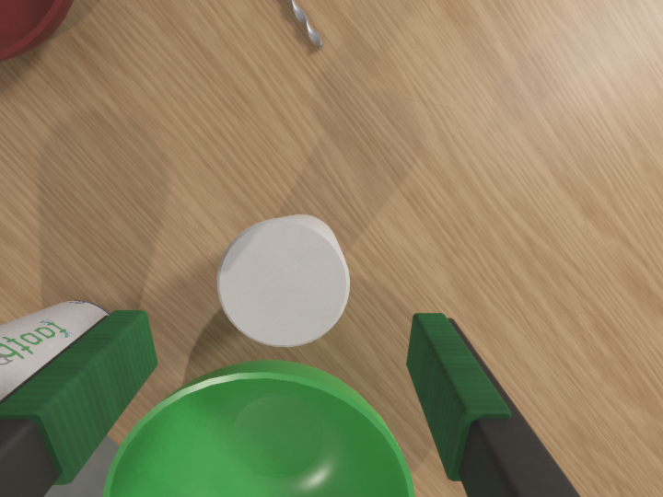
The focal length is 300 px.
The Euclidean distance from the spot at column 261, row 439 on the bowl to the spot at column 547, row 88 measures 28.3 cm.
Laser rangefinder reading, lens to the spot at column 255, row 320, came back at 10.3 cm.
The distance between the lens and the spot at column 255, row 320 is 10.3 cm.
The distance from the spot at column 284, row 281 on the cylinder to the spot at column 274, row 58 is 13.5 cm.
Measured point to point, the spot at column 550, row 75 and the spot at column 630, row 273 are 13.3 cm apart.
